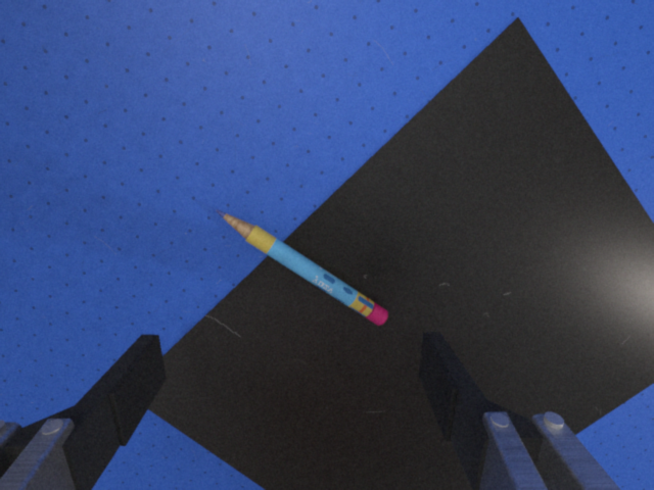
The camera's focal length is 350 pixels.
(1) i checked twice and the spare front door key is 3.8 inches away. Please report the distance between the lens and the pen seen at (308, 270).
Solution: roughly 6.5 inches
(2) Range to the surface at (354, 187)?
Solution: roughly 6.5 inches
